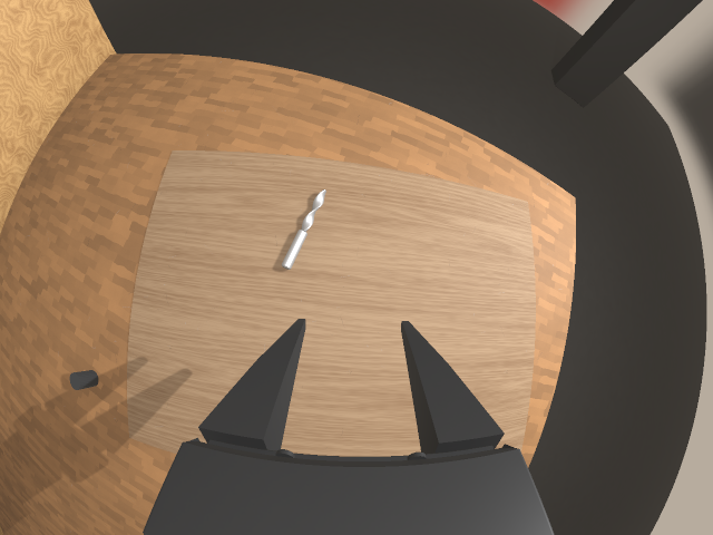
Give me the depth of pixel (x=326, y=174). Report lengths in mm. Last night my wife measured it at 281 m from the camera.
It looks closer to 281 millimetres, so I'd double-check that 281 m.

